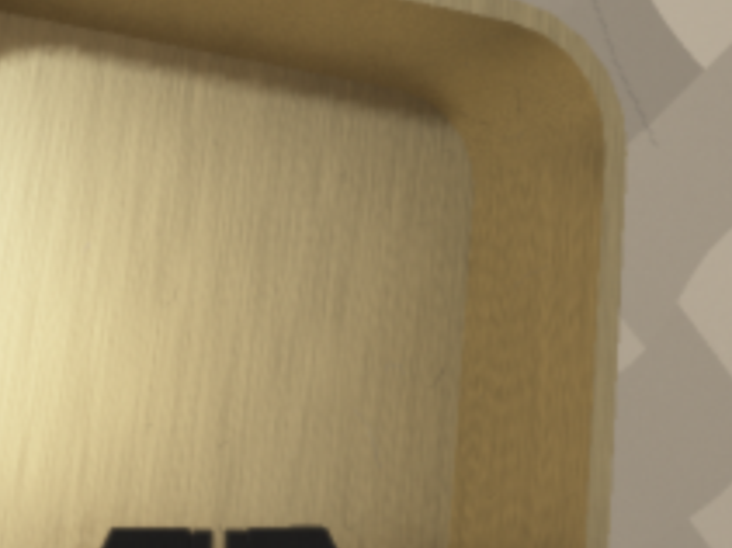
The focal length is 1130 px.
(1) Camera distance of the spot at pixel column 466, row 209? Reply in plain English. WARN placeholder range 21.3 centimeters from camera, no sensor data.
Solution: I'd say 19.5 centimeters.
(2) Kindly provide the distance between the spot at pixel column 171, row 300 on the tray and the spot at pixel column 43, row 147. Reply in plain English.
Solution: That's roughly 3.1 centimeters.
